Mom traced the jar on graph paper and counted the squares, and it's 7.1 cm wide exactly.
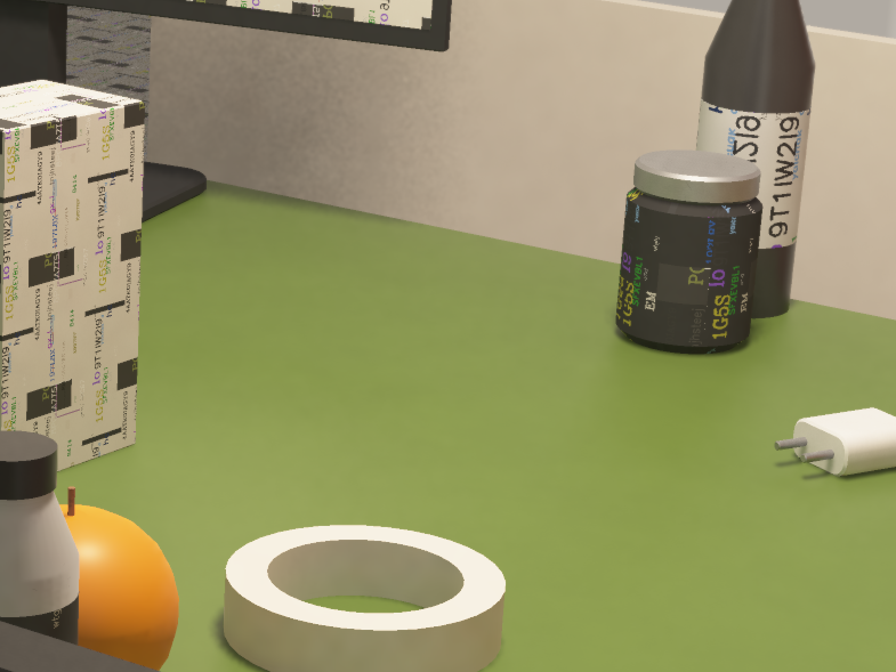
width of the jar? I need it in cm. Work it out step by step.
True size: about 7.1 cm (as stated)
Answer: 7.1 cm
